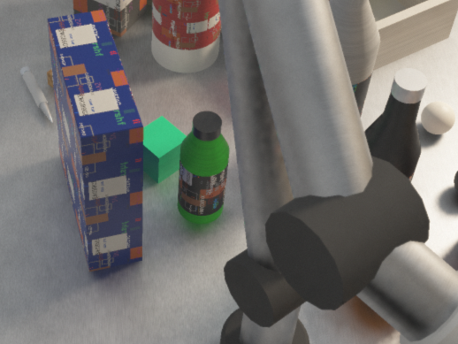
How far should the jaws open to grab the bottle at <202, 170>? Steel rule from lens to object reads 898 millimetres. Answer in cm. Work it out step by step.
Depth ≈ 89.8 cm, as given
Endpoints: (180, 165), (226, 169)
Size in pixels = sqrt((226 - 180)^2 + (169 - 165)^2) = 46 px
Focal length ≈ 930 px
Physical size = depth * size in pixels / focal length = 89.8 * 46 / 930 = 4.4 cm
